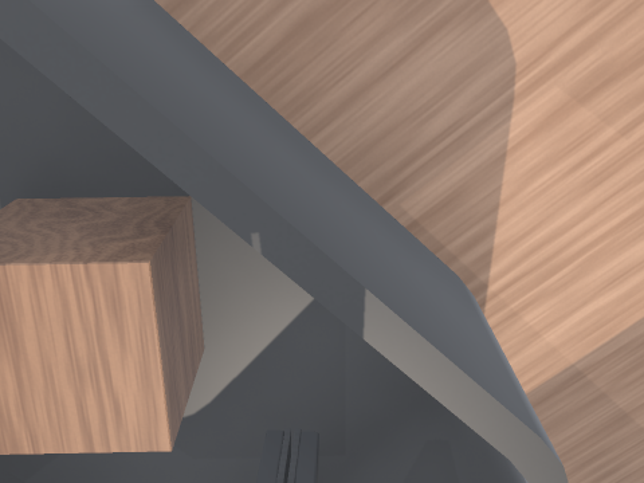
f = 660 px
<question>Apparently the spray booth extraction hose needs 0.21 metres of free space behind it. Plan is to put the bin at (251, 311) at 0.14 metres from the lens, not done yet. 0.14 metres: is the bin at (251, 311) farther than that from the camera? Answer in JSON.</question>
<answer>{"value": true}</answer>
